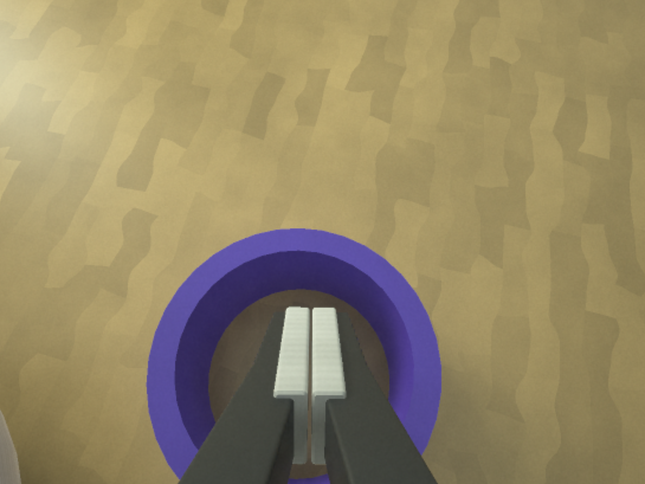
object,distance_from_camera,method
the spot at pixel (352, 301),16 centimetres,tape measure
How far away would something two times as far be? 32 centimetres
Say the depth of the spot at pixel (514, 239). 17.8 centimetres
